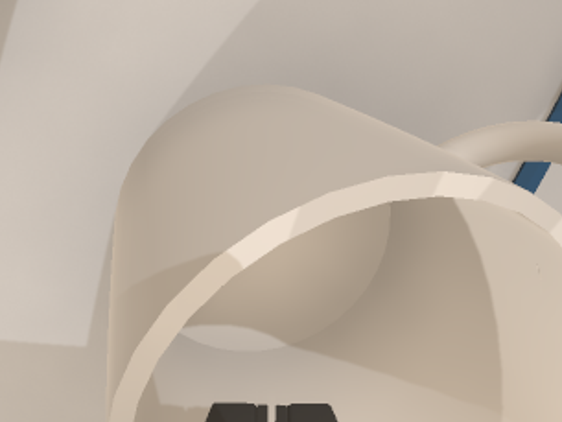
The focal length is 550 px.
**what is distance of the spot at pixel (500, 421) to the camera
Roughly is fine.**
About 10 centimetres

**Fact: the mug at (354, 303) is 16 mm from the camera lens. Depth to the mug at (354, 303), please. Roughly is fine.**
That 16 mm doesn't fit this picture. I'd estimate 16 centimetres.

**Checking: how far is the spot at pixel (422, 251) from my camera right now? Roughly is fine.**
About 14 centimetres

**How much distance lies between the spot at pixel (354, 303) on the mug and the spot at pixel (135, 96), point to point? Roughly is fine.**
About 9 centimetres

